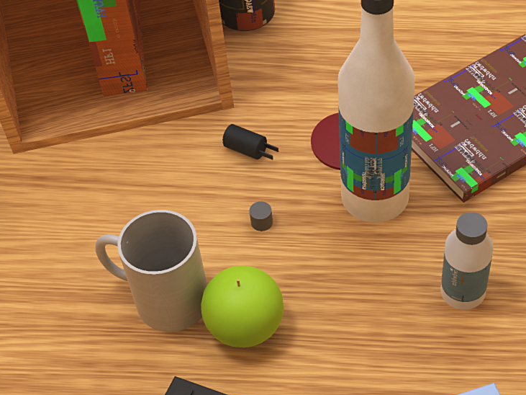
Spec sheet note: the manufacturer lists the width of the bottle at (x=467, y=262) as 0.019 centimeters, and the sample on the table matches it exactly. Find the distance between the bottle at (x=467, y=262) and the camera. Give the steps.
0.019 centimeters can't be right, so I'll go by the picture.
True size ≈ 4.6 cm
Opposite edges: (444, 257), (490, 264)
Apparent size = √((490 - 444)² + (264 - 257)²) = 47 px
Focal length ≈ 1120 px
Distance = focal length × true size / apparent size = 1120 × 4.6 / 47 = 109.6 cm
